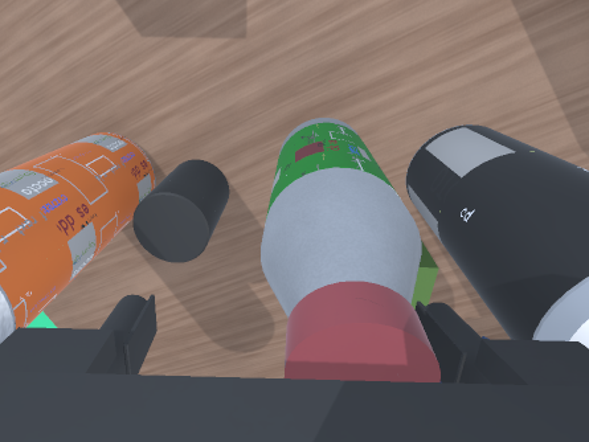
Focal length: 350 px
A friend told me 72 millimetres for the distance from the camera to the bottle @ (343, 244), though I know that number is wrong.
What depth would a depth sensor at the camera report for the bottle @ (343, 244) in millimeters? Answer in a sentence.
Along the camera's viewing axis, the bottle @ (343, 244) is 88 millimetres out.
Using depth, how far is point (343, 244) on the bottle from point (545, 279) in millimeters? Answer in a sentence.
From point (343, 244) on the bottle to point (545, 279) it is 53 millimetres.
